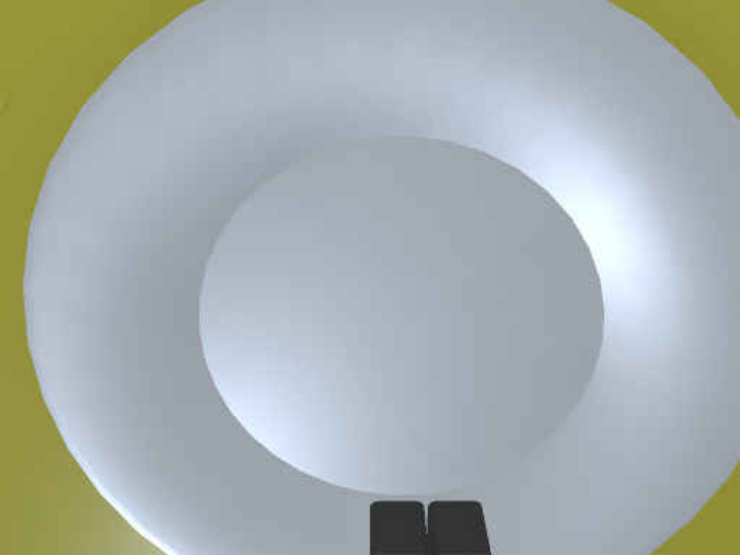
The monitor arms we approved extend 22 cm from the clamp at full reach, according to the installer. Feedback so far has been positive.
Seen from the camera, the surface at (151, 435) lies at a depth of 20.7 cm.
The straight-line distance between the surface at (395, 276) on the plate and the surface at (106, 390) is 8.3 cm.
